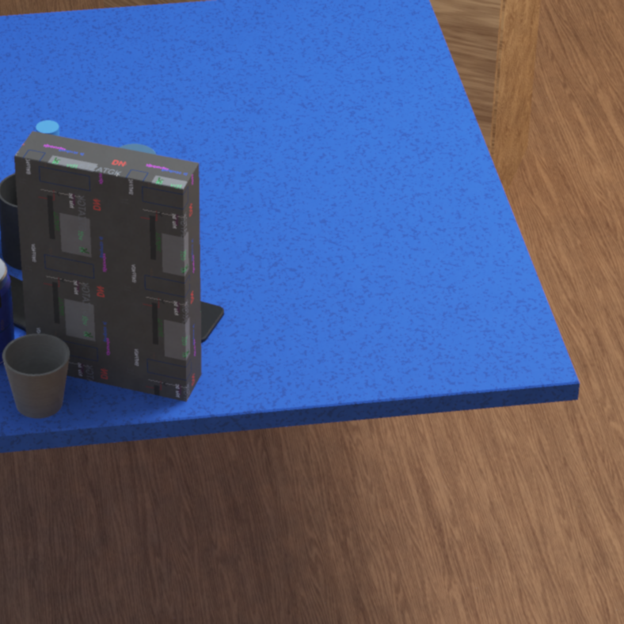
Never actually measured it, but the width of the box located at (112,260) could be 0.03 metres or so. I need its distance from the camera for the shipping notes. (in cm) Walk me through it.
Real size ≈ 21.8 cm
Edges: (21, 267), (199, 265)
Size in pixels = √((199 − 21)² + (267 − 265)²) = 178 px
Focal length ≈ 2430 px
Distance = focal length × real size ÷ size in pixels = 2430 × 21.8 ÷ 178 = 297.6 cm
